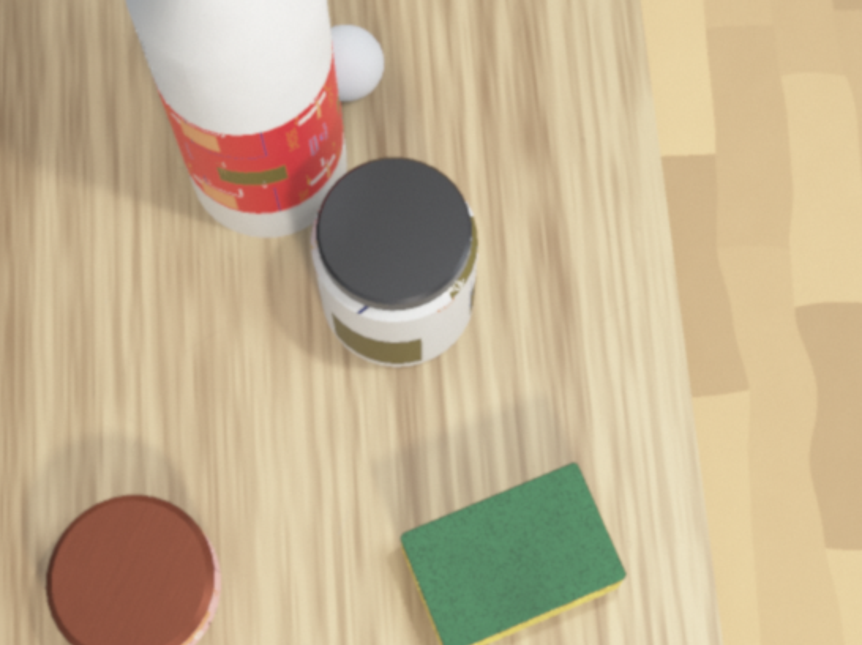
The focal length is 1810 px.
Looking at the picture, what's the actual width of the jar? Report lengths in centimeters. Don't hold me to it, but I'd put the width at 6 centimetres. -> Roughly 8 centimetres
